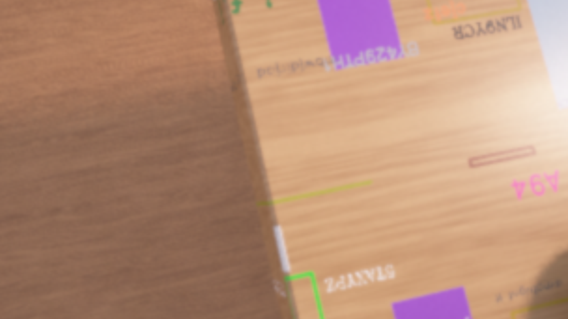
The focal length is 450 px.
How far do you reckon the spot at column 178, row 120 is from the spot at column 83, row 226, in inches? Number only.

12

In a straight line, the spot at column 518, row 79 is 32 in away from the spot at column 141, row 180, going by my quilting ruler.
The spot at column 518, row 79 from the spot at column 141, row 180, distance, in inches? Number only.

32

